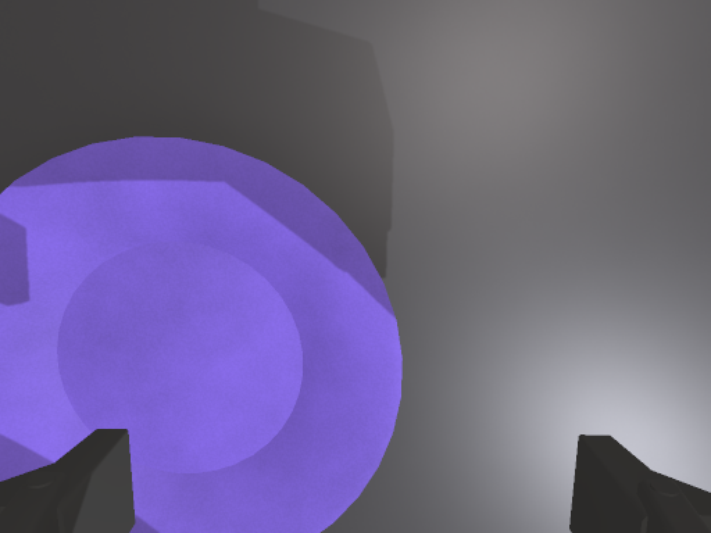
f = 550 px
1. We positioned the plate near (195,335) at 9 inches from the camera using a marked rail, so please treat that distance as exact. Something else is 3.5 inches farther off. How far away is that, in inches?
12.5 inches
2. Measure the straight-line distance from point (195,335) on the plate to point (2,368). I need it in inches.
around 3.1 inches
